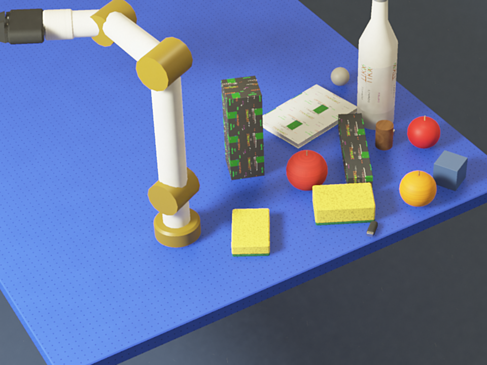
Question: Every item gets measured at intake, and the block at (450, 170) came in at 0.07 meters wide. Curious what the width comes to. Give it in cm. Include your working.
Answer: Actual span ≈ 7.0 cm (given)
There's nothing to calculate: the width is 7.0 cm.
